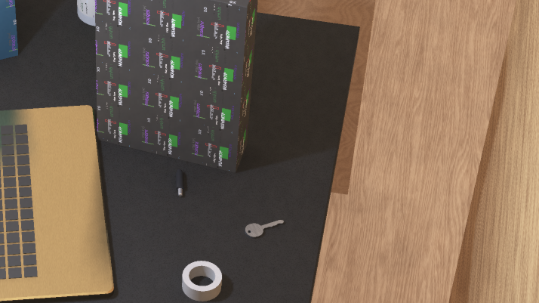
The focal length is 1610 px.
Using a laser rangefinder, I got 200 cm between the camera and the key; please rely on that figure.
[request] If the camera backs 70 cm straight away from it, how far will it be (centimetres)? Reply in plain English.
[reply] That comes to 270 cm.
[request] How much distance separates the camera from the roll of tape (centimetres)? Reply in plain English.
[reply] 195 cm from the camera.
